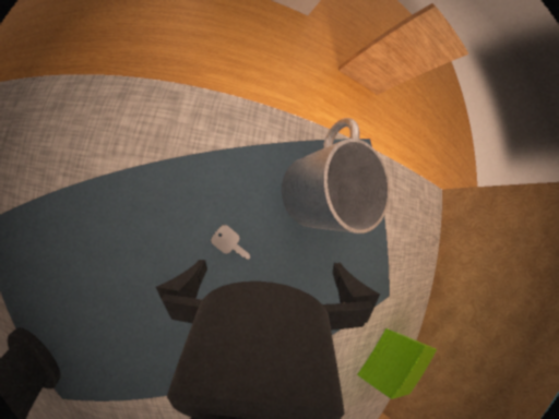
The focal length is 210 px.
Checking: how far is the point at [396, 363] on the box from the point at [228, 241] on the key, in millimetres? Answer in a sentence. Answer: As the crow flies, the point at [396, 363] on the box to the point at [228, 241] on the key is 339 millimeters.
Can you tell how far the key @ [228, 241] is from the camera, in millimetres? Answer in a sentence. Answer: Measured from the camera, the key @ [228, 241] is 196 millimeters away.
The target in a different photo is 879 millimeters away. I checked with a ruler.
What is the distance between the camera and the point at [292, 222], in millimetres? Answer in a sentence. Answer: In camera coordinates, the point at [292, 222] has a depth of 228 millimeters.
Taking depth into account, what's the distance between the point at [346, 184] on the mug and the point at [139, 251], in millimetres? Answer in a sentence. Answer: The Euclidean distance from the point at [346, 184] on the mug to the point at [139, 251] measures 236 millimeters.
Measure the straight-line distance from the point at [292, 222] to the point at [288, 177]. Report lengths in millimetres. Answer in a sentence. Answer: A straight line from the point at [292, 222] to the point at [288, 177] would be 50 millimeters long.
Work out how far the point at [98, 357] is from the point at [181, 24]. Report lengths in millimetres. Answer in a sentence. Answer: A string stretched from the point at [98, 357] to the point at [181, 24] would measure 1445 millimeters.
